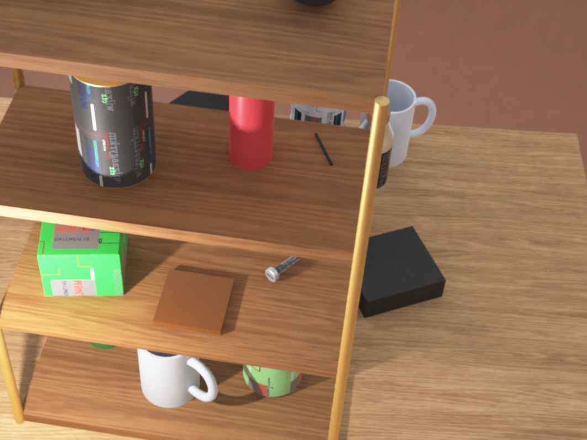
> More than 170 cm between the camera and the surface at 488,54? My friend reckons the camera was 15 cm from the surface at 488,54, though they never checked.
Yep
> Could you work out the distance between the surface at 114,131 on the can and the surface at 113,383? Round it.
41 cm
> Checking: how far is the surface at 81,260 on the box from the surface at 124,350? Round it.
23 cm
